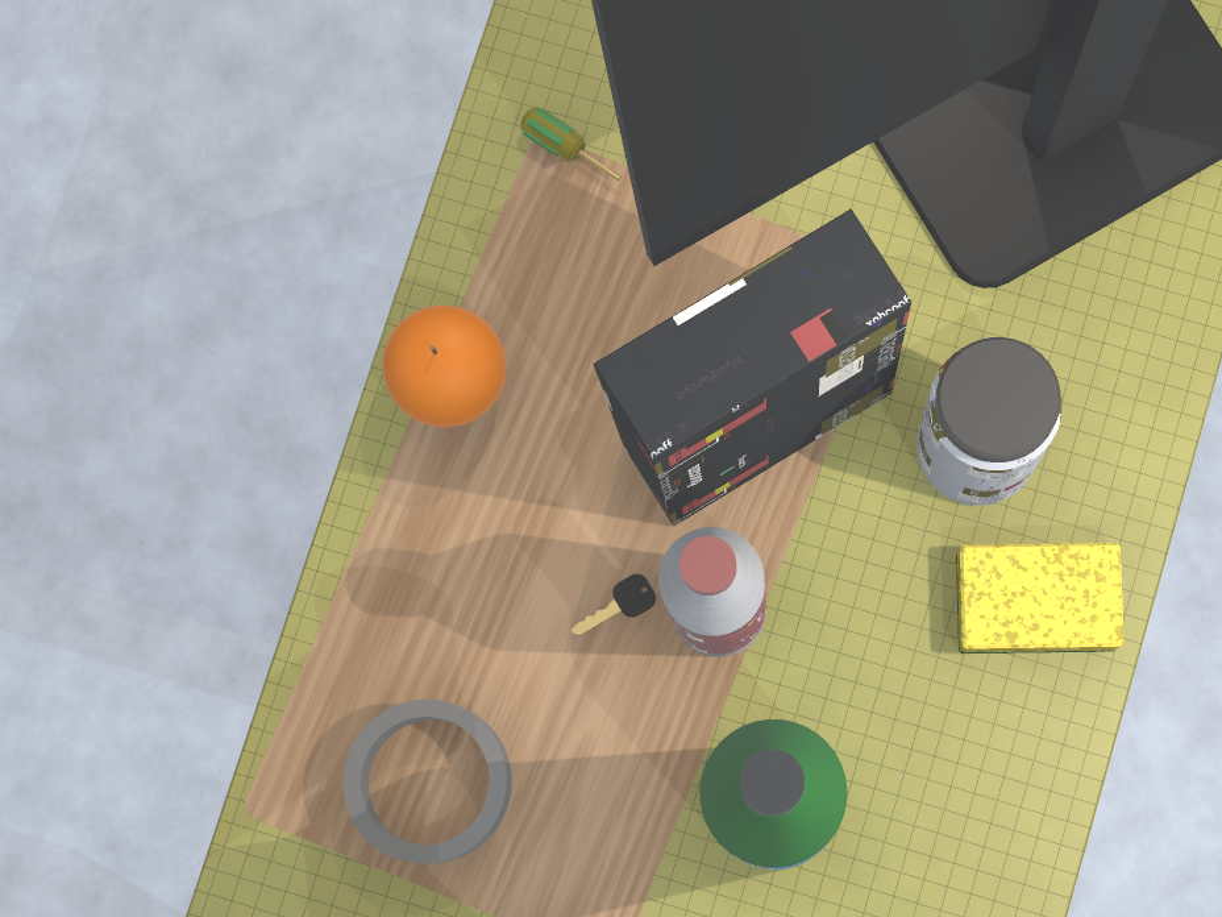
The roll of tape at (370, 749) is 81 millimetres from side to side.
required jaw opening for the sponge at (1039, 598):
52 millimetres
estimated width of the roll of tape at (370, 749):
81 millimetres
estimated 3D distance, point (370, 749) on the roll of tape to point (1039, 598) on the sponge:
334 millimetres
